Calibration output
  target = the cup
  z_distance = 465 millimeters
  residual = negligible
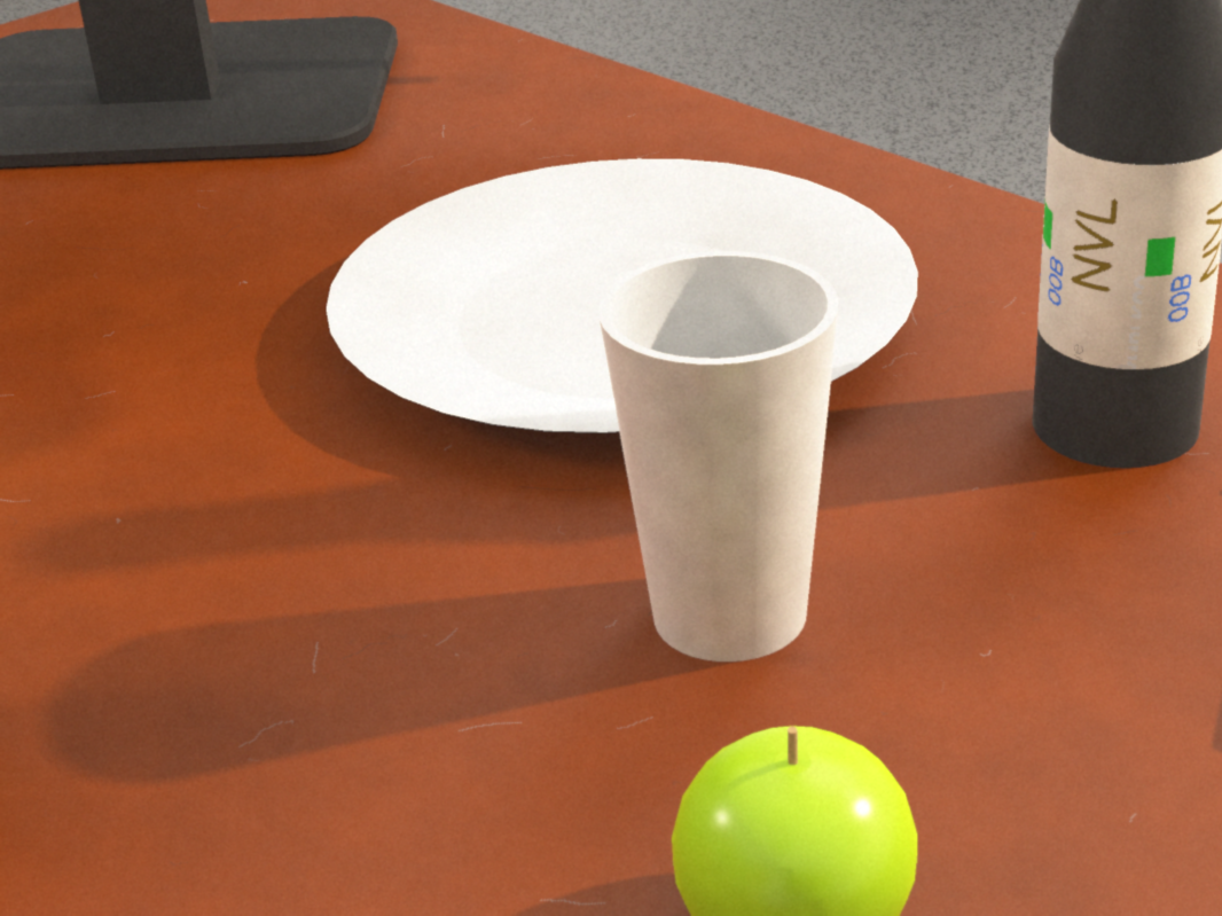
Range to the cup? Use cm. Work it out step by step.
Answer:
Depth = 46.5 cm (given)
So the depth is 46.5 cm.
